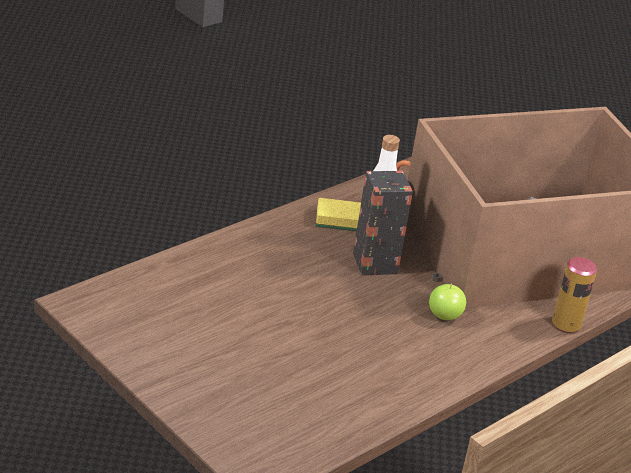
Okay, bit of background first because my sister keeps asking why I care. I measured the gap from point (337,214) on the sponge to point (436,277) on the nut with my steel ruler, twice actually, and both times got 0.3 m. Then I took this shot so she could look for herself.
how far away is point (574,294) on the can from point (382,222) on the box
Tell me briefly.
0.46 m
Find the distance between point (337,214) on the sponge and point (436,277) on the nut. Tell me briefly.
0.3 m, as you mentioned.
